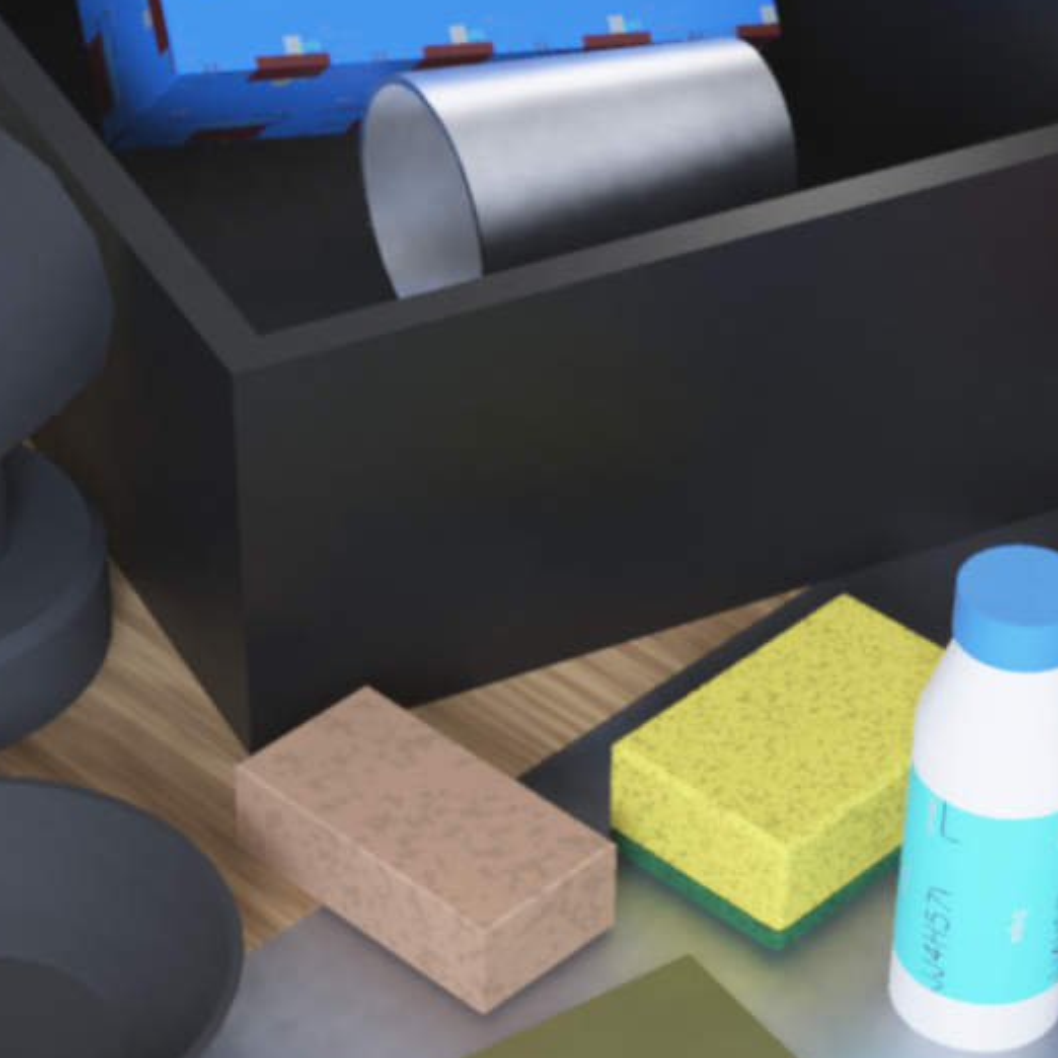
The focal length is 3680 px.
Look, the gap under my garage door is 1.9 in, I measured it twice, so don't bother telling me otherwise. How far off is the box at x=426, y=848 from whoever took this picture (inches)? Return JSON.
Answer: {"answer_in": 35.1}
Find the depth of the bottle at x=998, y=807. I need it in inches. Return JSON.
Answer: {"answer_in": 32.7}
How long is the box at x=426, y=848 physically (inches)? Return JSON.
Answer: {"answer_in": 3.6}
